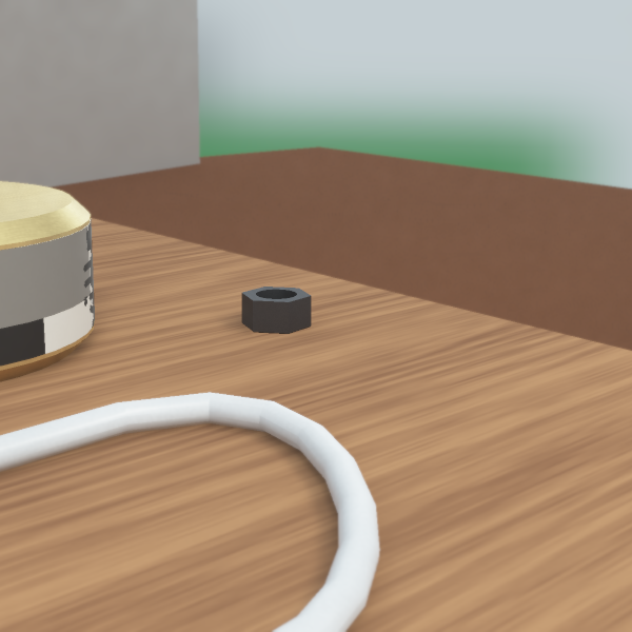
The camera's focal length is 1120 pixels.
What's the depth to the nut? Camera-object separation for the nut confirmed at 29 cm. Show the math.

Distance ~ 29.0 cm (your figure)
No estimate is needed, so the answer is 29.0 cm.
